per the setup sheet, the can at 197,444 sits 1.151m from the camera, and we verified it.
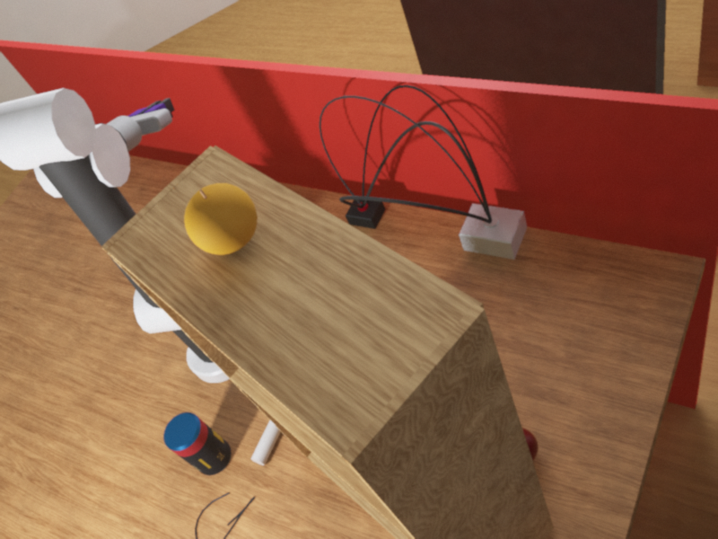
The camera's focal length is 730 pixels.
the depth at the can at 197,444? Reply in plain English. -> The depth of the can at 197,444 is 1.151m.
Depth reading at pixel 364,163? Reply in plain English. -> Relative to the camera, pixel 364,163 sits at a depth of 1.378m.
